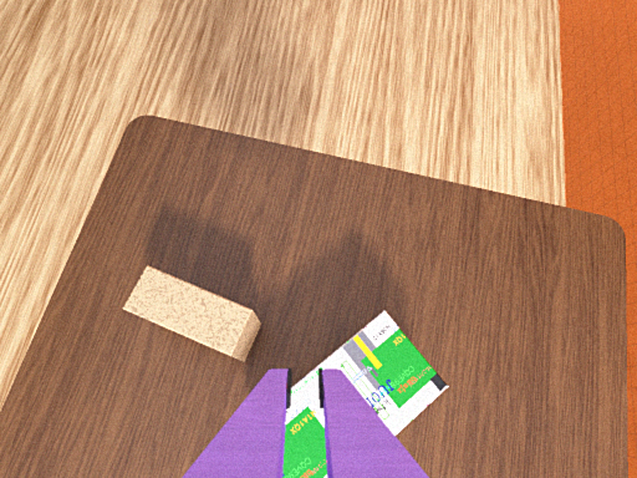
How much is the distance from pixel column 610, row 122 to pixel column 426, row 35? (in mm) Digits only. 703
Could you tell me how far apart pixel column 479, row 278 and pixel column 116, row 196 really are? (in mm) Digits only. 275
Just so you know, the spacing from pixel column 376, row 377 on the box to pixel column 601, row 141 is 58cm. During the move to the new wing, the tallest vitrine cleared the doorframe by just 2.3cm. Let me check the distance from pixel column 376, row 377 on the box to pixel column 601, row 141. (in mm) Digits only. 580
